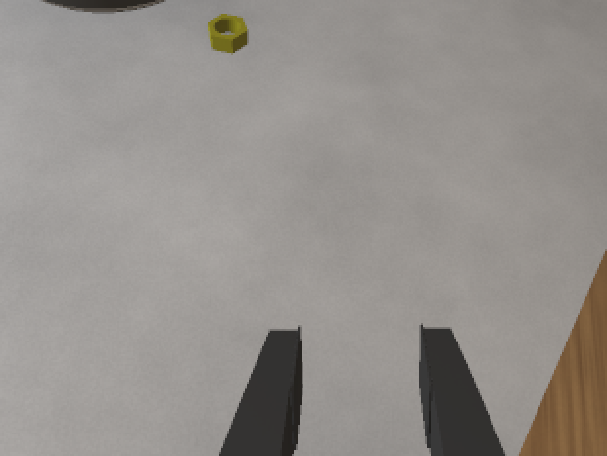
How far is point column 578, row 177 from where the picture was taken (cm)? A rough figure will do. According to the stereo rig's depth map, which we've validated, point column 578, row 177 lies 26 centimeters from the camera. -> From what you told me, 26 centimeters.
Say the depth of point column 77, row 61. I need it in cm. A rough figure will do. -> The depth is 28 centimeters.
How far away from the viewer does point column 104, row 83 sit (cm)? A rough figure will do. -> It's 28 centimeters away.
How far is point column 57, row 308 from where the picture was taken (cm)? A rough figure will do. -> 23 centimeters.
